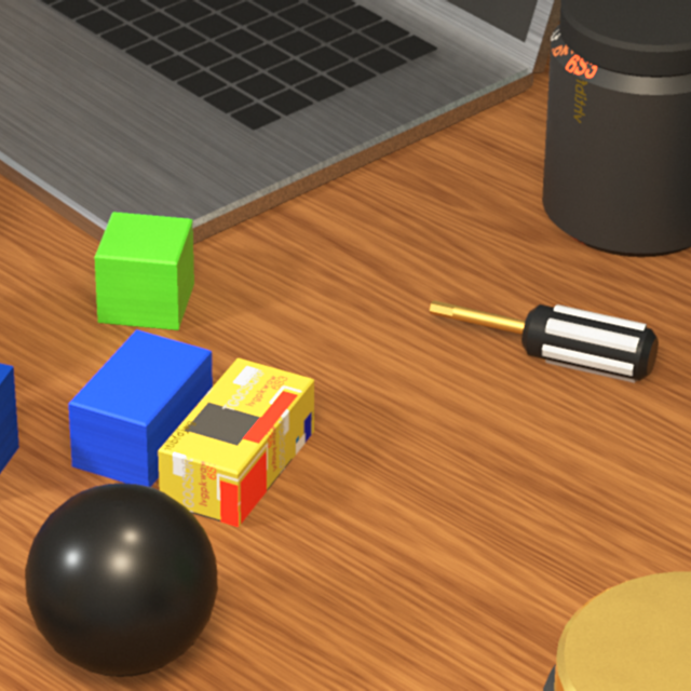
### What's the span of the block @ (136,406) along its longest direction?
6.1 cm

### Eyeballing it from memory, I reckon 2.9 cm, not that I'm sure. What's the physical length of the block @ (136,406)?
6.1 cm

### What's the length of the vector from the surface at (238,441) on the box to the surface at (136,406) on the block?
4.1 cm

